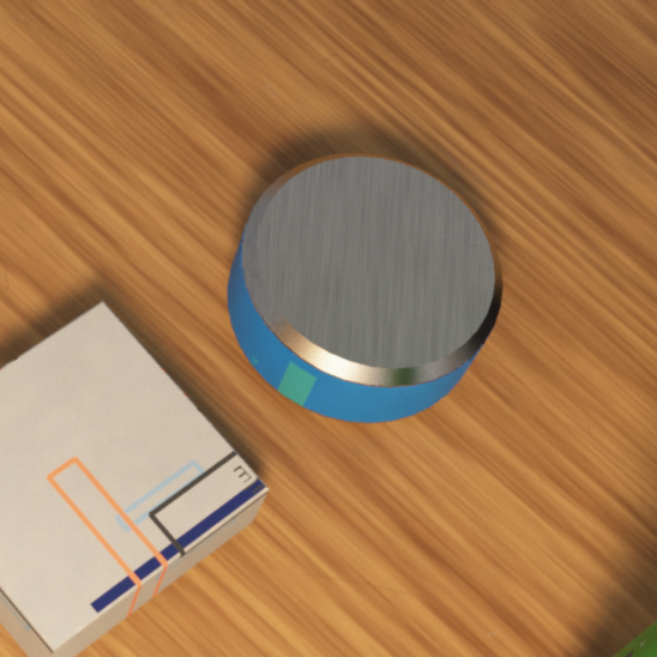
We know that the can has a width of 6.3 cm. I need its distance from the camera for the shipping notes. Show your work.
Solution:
Actual size = 6.3 cm (as stated)
Endpoints: (241, 240), (486, 338)
Size in pixels = sqrt((486 - 241)^2 + (338 - 240)^2) = 264 px
Focal length: about 1750 px
Distance = focal length * actual size / size in pixels = 1750 * 6.3 / 264 = 41.8 cm
